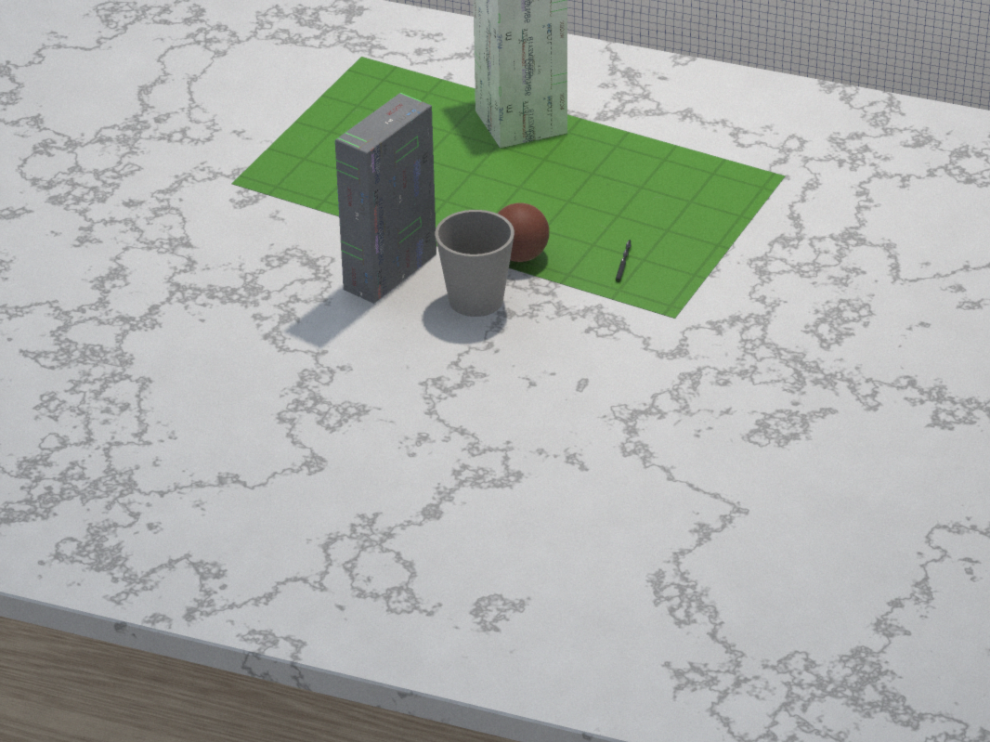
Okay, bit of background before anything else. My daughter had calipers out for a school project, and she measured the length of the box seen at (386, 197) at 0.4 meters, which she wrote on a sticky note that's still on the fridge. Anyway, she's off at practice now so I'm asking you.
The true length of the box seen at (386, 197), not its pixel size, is 0.4 meters.
